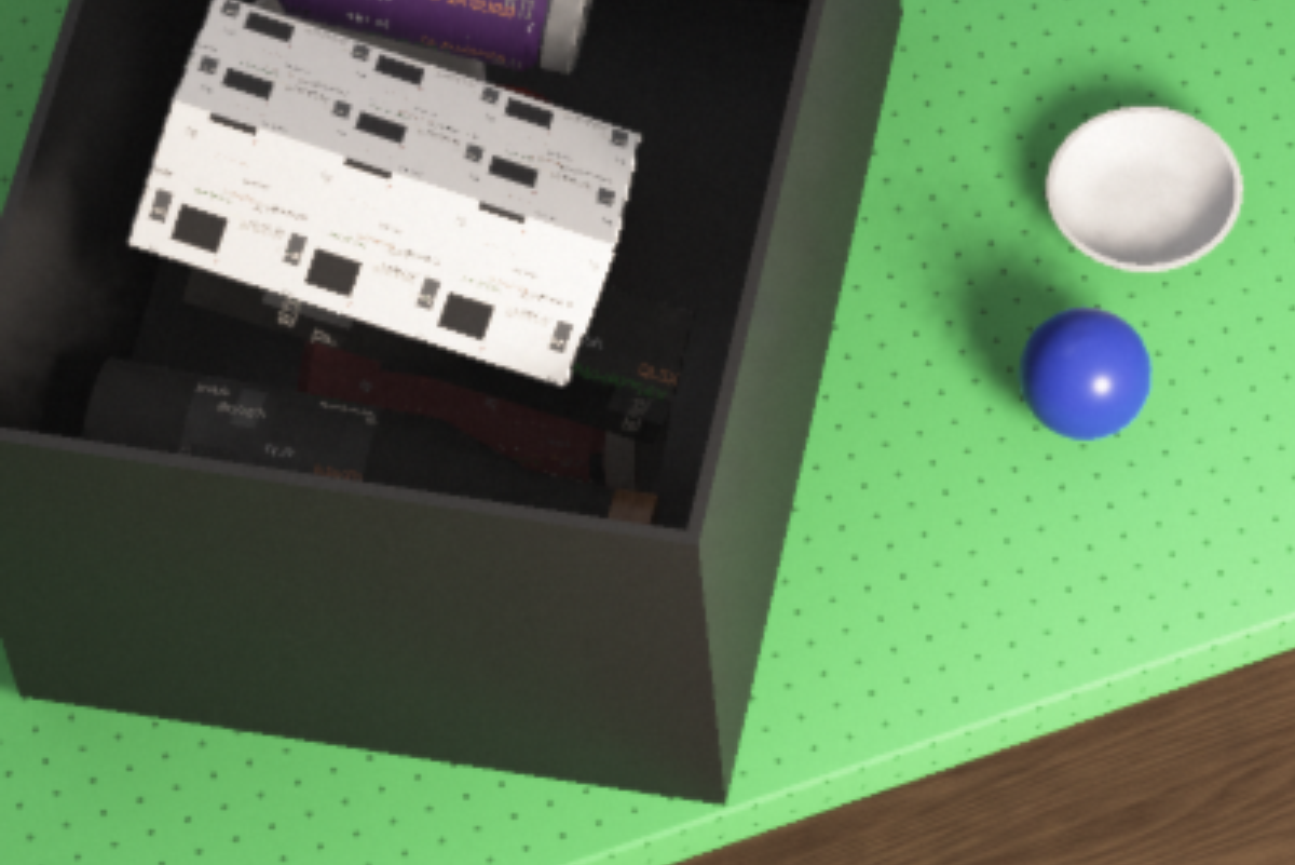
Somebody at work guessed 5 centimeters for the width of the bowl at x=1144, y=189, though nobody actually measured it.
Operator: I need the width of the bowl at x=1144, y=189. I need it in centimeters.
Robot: 8
